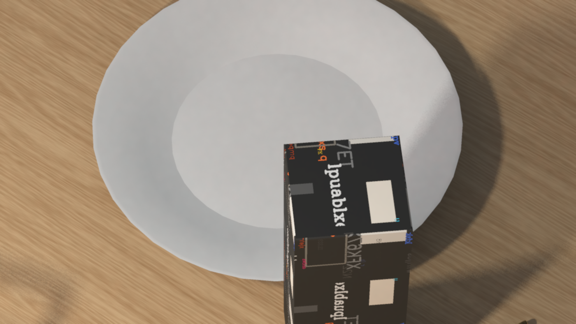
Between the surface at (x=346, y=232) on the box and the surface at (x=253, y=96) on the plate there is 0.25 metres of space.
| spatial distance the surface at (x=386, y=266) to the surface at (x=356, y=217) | 0.04 metres. |
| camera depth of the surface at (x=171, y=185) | 1.42 metres. |
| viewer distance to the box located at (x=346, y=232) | 1.22 metres. |
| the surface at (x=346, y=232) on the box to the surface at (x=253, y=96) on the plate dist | 0.25 metres. |
